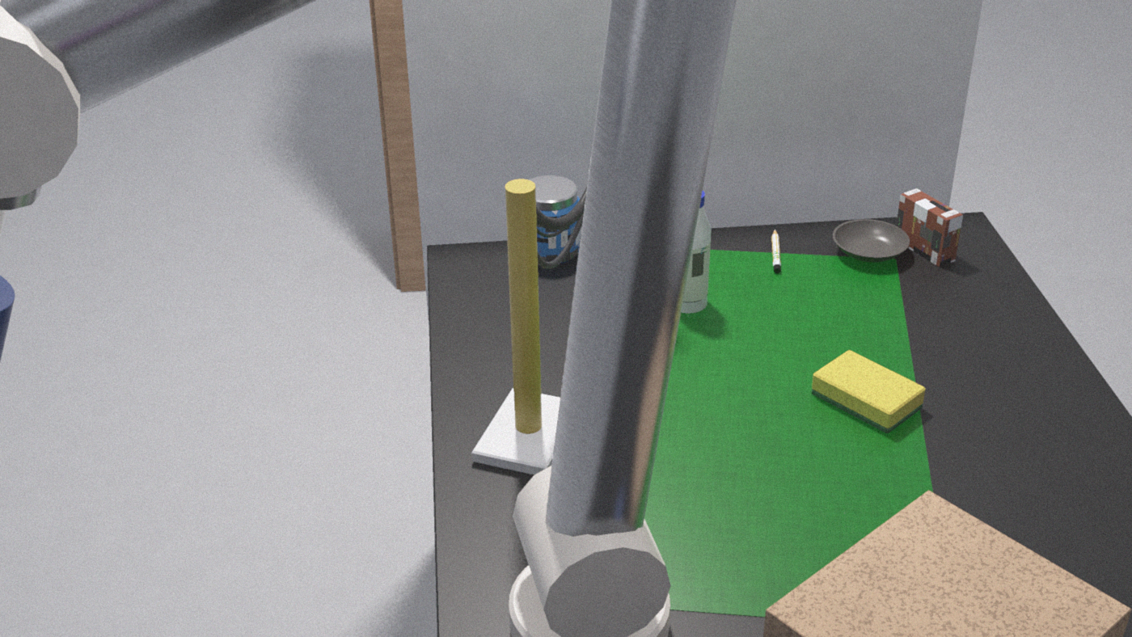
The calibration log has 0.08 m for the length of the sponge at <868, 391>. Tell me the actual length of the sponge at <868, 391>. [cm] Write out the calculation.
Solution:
Physical size ≈ 8.0 cm (your figure)
There's nothing to calculate: the length is 8.0 cm.
